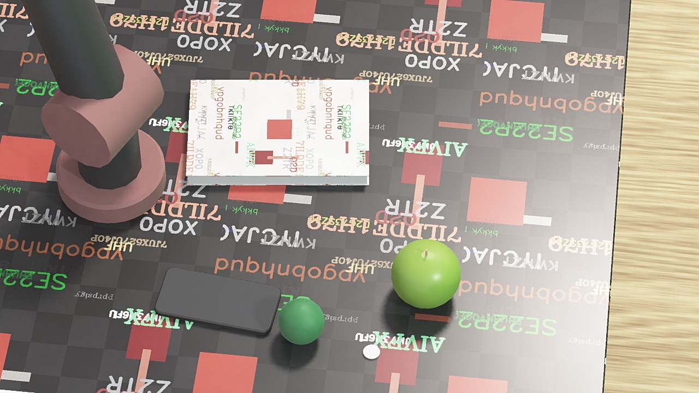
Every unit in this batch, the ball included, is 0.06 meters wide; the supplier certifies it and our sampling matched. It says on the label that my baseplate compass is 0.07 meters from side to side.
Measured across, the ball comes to 0.06 meters.
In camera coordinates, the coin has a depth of 3.52 meters.
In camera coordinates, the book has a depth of 3.72 meters.
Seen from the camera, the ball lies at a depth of 3.49 meters.
